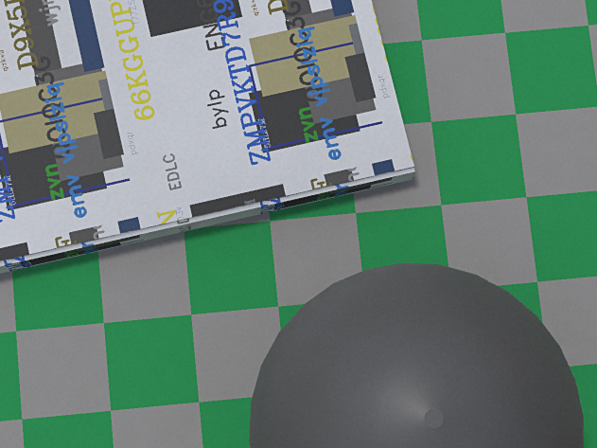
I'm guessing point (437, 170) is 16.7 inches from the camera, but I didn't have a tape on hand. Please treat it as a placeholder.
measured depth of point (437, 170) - 14.3 inches
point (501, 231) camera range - 14.2 inches
